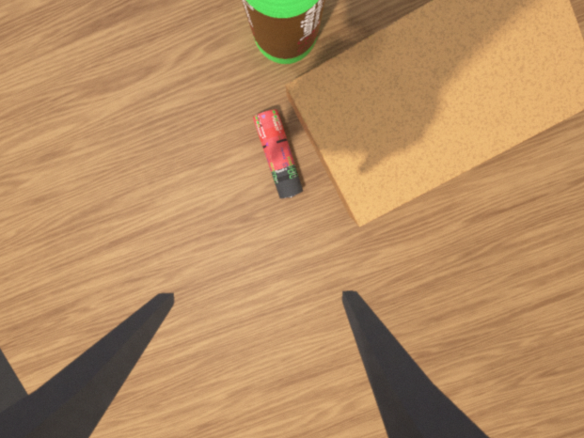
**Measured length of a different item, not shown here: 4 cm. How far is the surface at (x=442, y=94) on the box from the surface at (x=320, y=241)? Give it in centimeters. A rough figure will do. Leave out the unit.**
15

